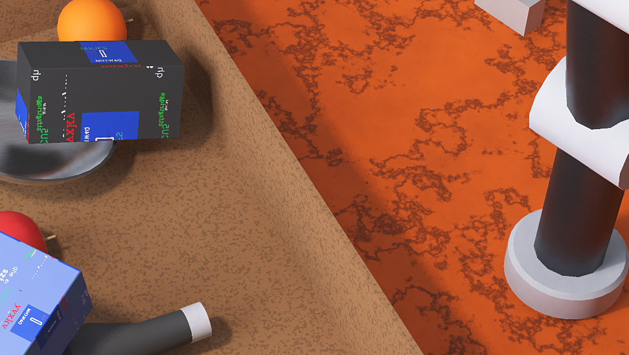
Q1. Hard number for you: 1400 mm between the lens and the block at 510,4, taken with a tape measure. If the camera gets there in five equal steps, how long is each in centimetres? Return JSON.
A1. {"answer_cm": 28}

